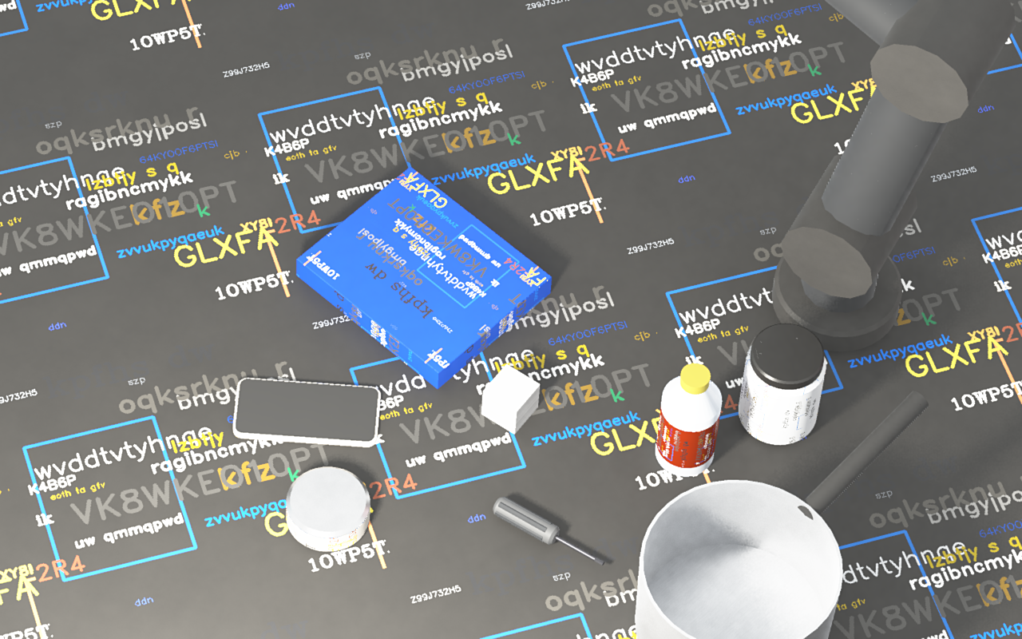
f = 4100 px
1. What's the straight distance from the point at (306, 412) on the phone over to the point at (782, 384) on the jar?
0.49 m
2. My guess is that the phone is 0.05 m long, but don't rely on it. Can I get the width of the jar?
0.08 m
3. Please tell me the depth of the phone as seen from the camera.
4.24 m
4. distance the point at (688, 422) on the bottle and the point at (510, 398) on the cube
0.2 m
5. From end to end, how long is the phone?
0.15 m
